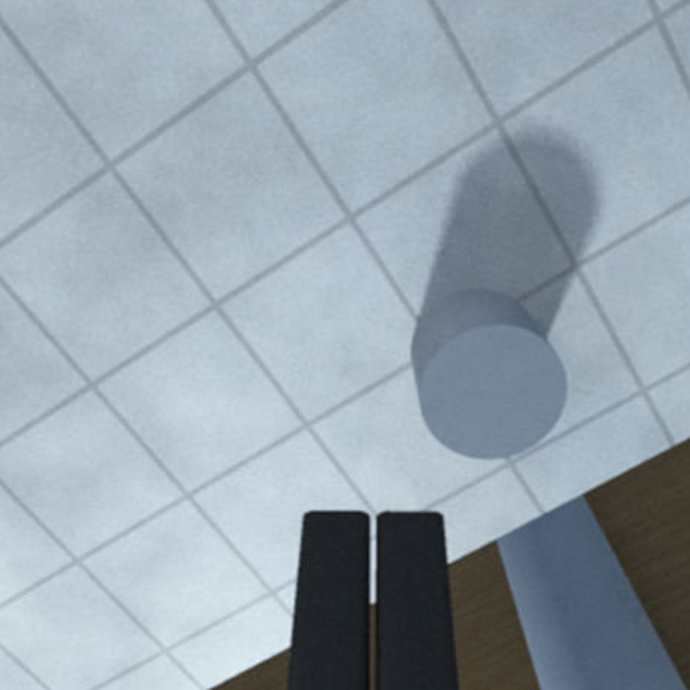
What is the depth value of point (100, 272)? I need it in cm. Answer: 18.2 cm
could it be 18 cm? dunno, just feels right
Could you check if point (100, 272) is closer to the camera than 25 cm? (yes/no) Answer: Yes
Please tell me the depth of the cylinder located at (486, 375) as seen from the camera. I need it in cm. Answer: 16 cm
